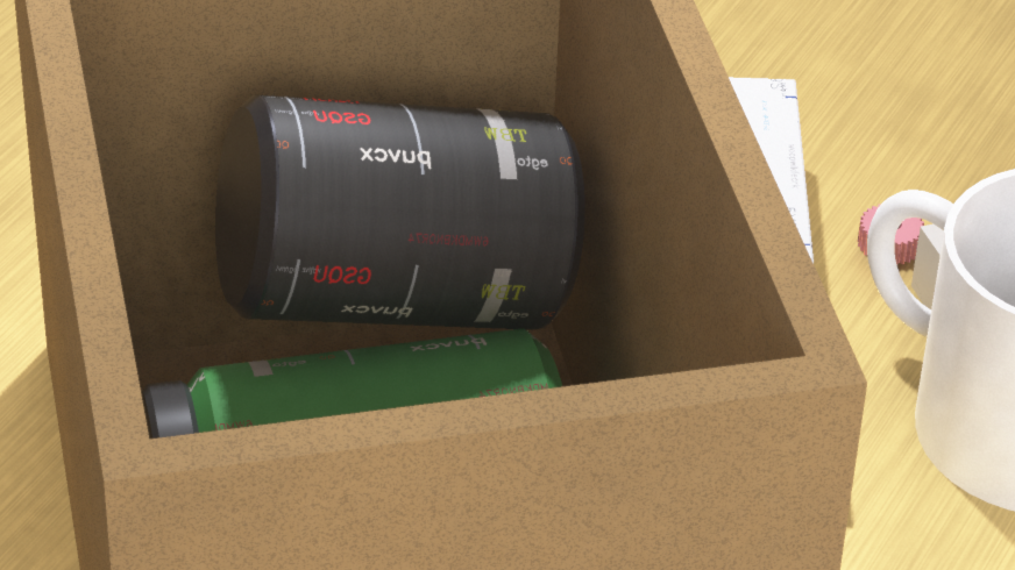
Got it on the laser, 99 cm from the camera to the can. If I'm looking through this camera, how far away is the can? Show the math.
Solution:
Depth = 99.0 cm (from the question)
No estimate is needed, so the answer is 99.0 cm.
